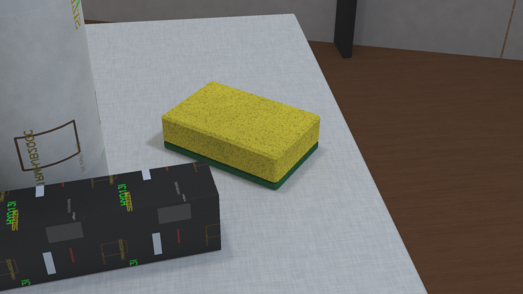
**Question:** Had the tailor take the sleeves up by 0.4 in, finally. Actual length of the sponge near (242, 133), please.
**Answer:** 4.4 in

